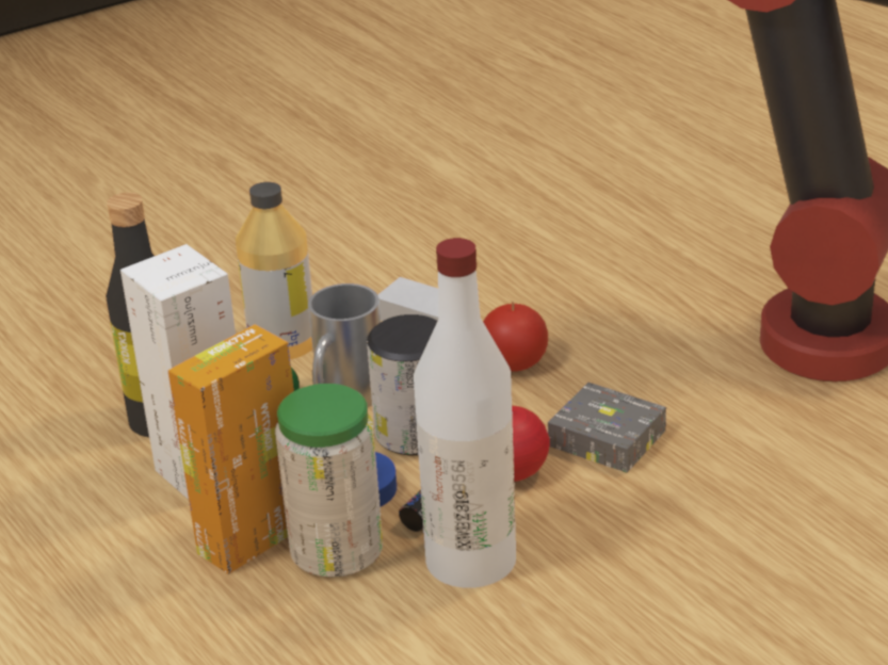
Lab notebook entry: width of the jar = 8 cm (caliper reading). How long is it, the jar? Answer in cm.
17 cm end to end.
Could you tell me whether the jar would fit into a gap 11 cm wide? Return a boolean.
True
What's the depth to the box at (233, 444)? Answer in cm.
150 cm from the camera.
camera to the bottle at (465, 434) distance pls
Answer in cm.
That's 145 cm.
